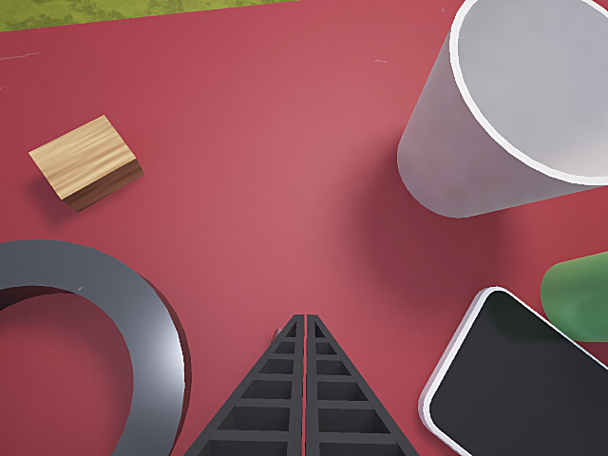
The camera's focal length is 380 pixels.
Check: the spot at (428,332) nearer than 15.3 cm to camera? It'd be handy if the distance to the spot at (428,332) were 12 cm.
no
